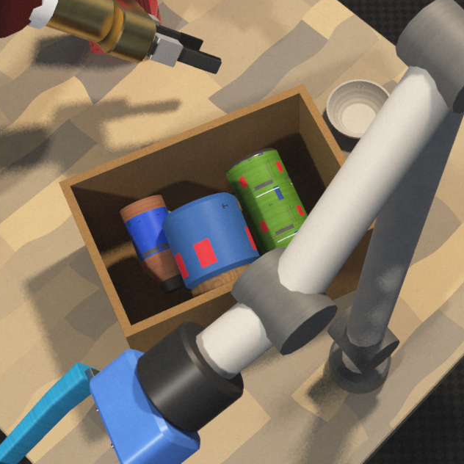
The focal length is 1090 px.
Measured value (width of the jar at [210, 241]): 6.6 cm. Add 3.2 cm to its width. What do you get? 9.8 cm
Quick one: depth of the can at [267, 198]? about 95.1 cm
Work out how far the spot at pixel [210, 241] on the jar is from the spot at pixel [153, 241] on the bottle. about 6.8 cm
